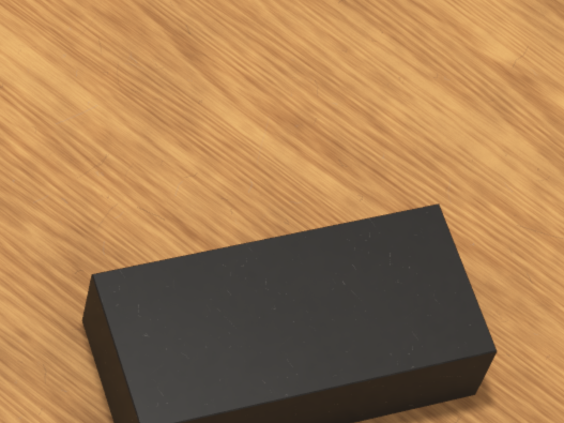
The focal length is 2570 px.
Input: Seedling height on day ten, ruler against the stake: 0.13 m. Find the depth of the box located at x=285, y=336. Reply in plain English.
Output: The z-distance from the camera to the box located at x=285, y=336 is 1.66 m.
